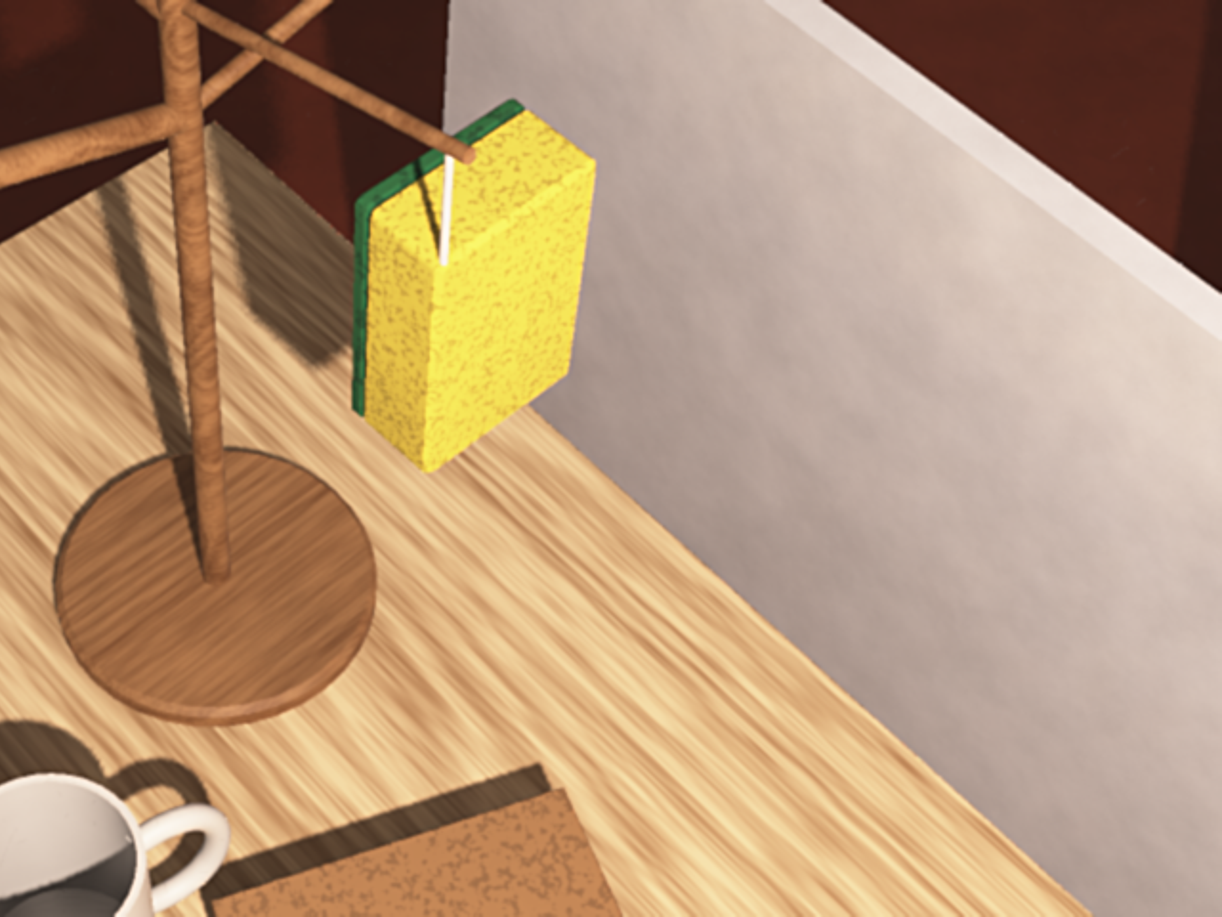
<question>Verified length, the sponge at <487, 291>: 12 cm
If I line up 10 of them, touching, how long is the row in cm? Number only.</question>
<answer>120</answer>
